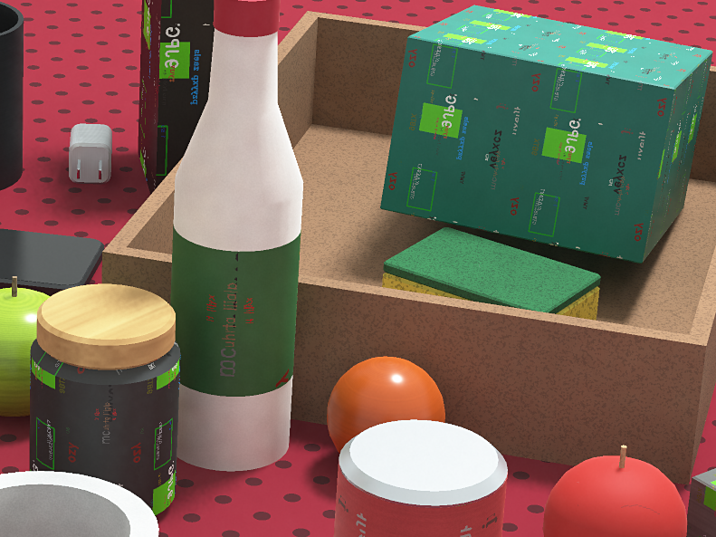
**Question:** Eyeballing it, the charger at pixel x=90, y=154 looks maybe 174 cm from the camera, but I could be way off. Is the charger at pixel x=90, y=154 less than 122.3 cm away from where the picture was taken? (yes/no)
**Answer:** No

